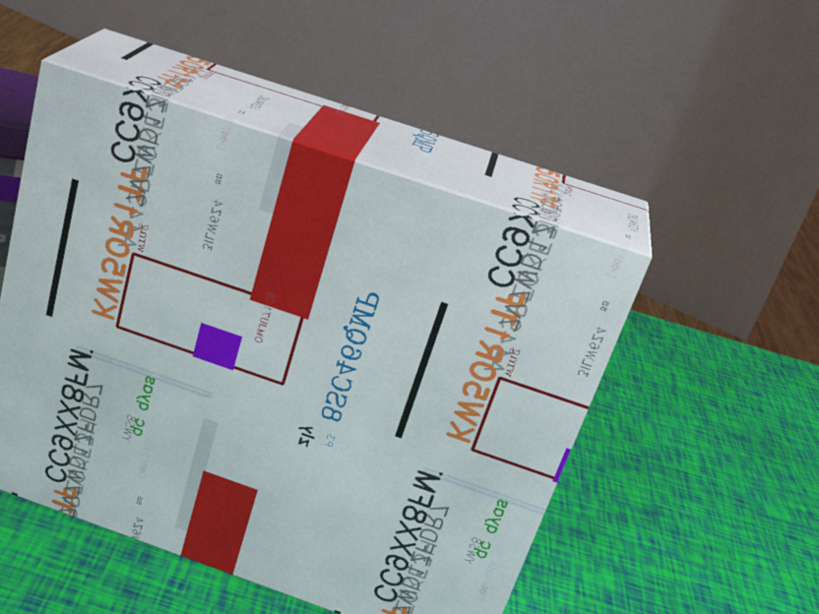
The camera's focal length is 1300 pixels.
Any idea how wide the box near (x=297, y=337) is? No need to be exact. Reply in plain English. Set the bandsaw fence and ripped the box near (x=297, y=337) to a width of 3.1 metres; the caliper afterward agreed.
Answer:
3.1 metres can't be right. It looks like about 0.2 metres.
